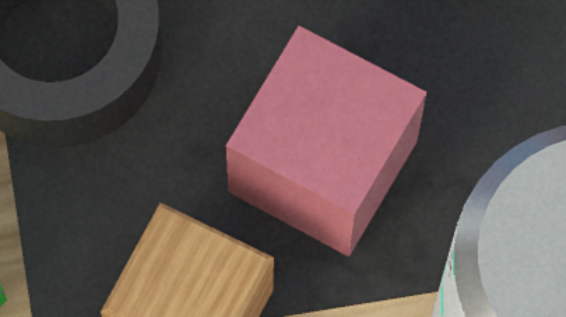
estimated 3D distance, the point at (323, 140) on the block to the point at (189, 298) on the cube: 1.9 in
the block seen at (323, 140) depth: 19.9 in
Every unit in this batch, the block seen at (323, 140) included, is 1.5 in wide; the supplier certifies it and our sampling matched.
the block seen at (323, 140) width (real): 1.5 in
